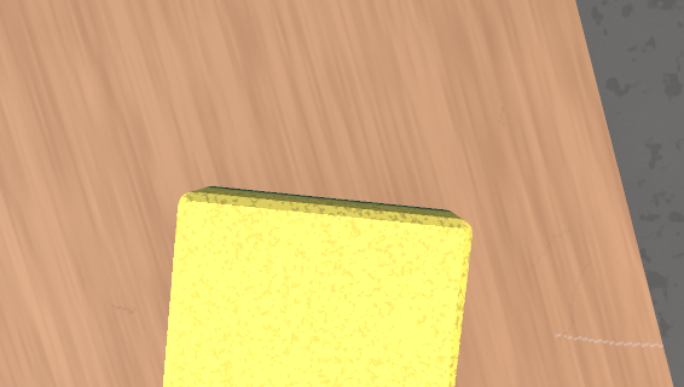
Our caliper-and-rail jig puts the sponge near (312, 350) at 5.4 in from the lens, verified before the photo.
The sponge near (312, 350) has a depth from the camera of 5.4 in.
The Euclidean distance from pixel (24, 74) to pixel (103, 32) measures 0.7 in.
